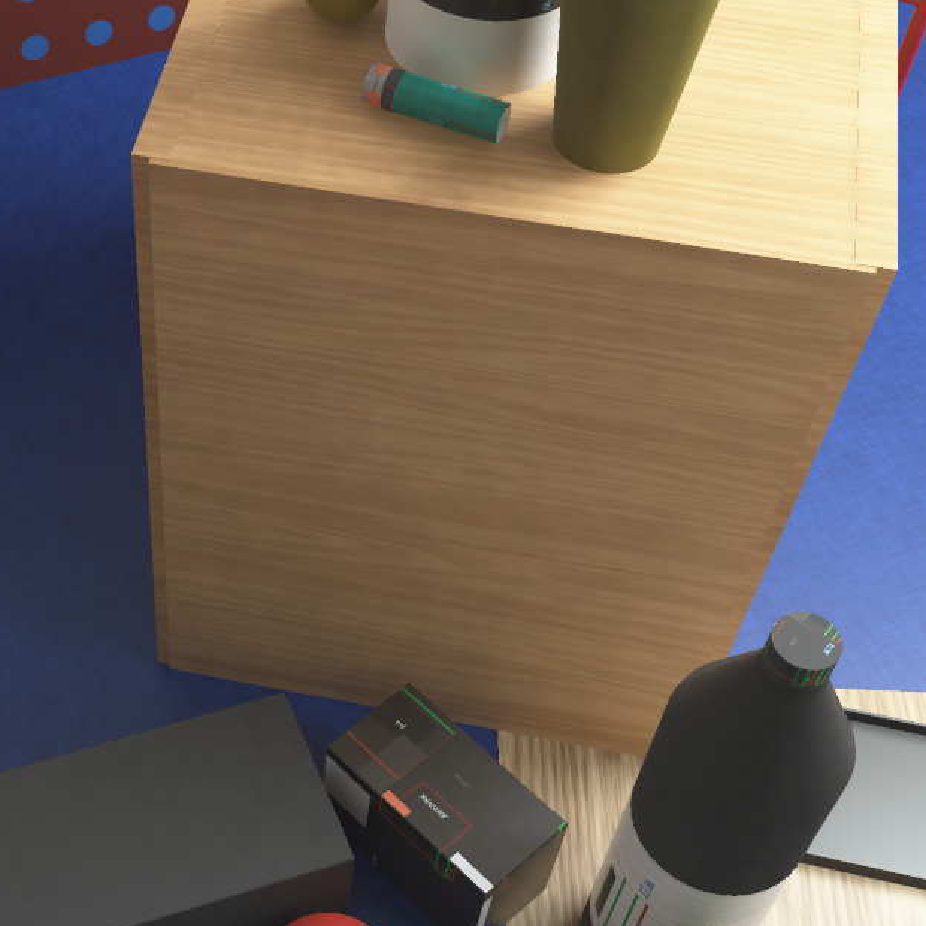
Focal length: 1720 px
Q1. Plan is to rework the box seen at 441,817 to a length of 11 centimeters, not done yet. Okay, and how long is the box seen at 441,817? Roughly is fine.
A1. around 14 centimeters

